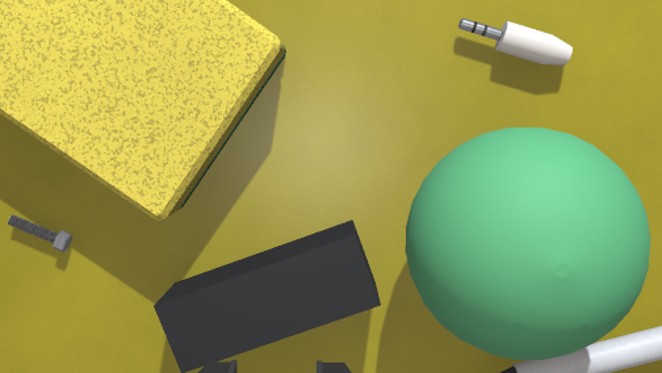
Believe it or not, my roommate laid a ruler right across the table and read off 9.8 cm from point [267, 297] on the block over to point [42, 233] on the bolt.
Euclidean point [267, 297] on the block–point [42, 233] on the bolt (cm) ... 9.8
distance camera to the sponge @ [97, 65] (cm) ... 22.2
